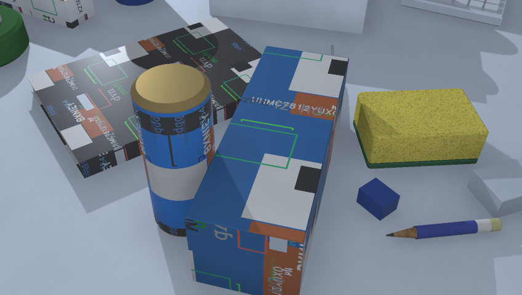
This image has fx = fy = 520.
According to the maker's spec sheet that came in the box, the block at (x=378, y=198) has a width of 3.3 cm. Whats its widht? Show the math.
Actual size = 3.3 cm (as stated)
Answer: 3.3 cm
